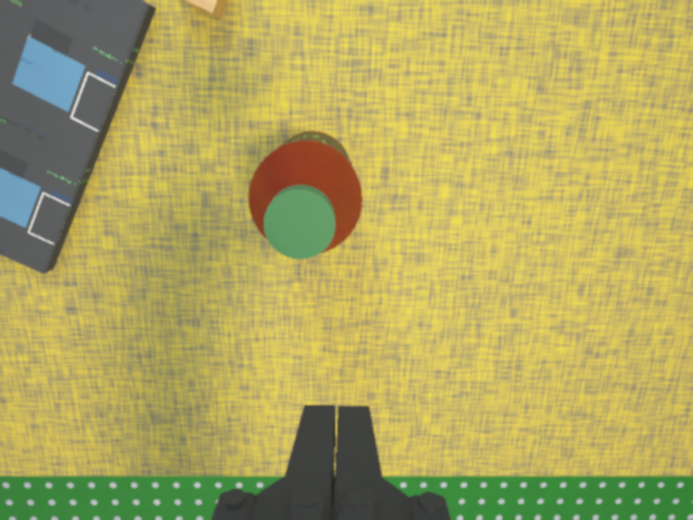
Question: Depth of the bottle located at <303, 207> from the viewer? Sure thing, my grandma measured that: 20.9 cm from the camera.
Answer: The camera is 20.9 cm from the bottle located at <303, 207>.

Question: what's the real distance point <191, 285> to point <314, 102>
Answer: Straight line: 18 cm.

